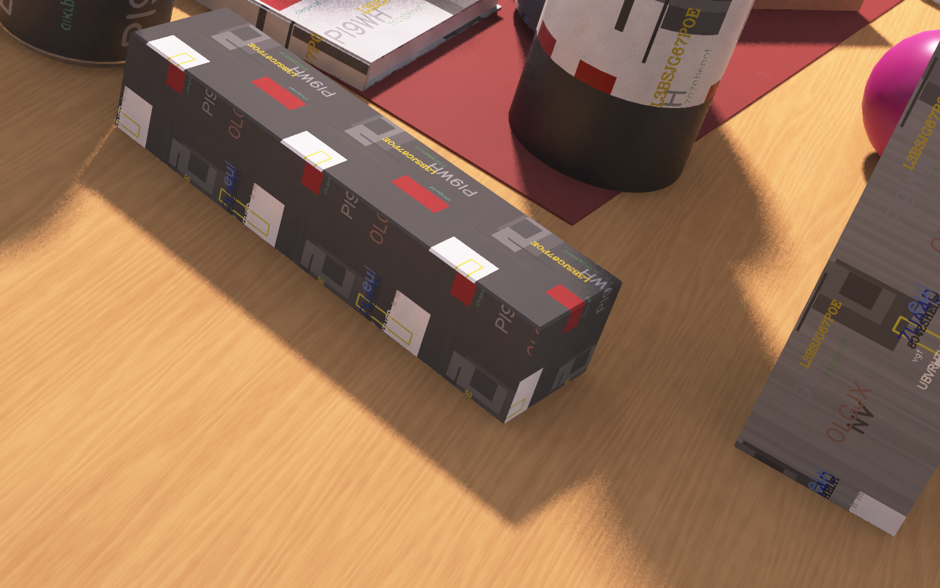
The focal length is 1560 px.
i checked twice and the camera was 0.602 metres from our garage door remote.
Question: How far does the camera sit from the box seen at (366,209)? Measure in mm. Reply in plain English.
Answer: The z-distance from the camera to the box seen at (366,209) is 492 mm.

